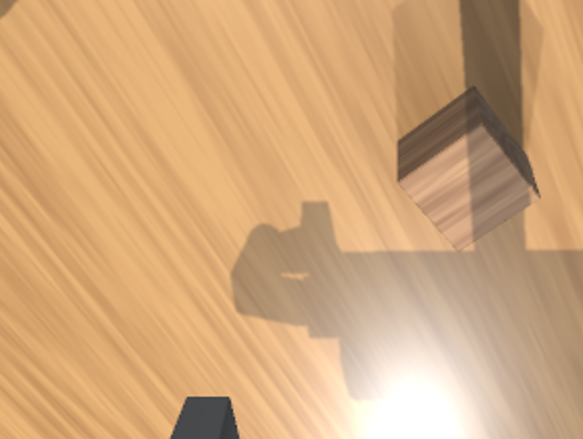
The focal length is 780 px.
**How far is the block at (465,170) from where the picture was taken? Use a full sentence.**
Measured from the camera, the block at (465,170) is 7.6 in away.

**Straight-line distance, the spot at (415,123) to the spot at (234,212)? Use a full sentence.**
In the real scene, the spot at (415,123) and the spot at (234,212) are separated by 2.4 in, point to point.

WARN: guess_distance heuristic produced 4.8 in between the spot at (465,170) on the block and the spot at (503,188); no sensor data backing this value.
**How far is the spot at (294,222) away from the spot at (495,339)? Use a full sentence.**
The Euclidean distance from the spot at (294,222) to the spot at (495,339) measures 3.1 in.

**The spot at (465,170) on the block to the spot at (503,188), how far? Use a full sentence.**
The vector from the spot at (465,170) on the block to the spot at (503,188) has a length of 0.4 in.

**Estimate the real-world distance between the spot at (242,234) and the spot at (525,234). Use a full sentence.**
From the spot at (242,234) to the spot at (525,234) it is 3.4 in.

